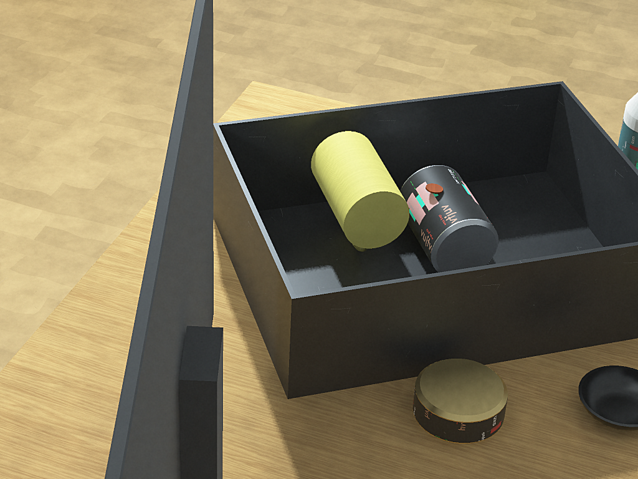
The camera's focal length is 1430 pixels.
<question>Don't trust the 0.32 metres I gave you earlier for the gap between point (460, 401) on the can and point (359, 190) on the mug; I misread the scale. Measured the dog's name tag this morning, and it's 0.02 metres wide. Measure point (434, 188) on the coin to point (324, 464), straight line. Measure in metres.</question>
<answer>0.35 m</answer>
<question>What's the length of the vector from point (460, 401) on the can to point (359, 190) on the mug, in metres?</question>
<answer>0.25 m</answer>
